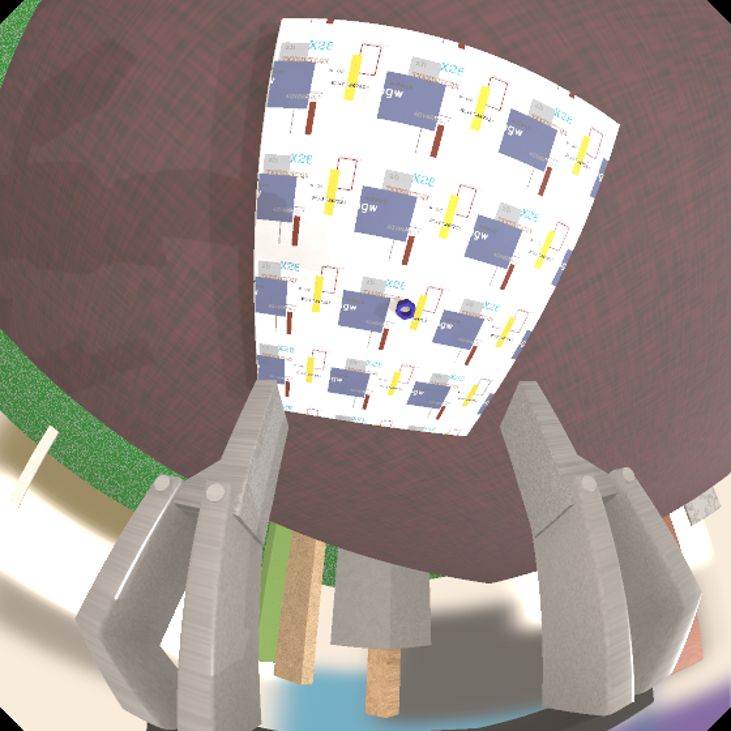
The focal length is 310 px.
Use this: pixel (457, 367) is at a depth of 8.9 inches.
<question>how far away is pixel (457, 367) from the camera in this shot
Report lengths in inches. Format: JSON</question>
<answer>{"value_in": 8.9}</answer>
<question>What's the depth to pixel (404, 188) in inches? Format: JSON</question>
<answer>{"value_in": 5.7}</answer>
